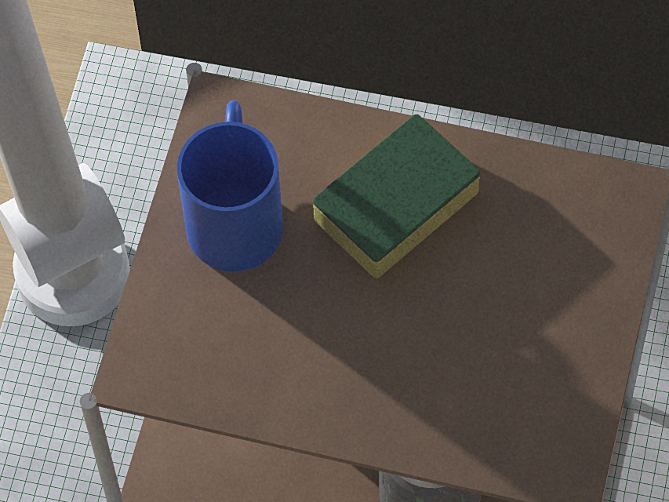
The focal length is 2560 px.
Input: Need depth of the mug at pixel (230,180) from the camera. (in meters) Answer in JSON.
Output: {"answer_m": 1.92}
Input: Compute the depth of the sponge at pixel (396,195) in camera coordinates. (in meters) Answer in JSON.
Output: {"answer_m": 1.89}
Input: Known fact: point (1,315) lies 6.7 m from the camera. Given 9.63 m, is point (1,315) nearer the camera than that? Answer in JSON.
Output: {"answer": true}
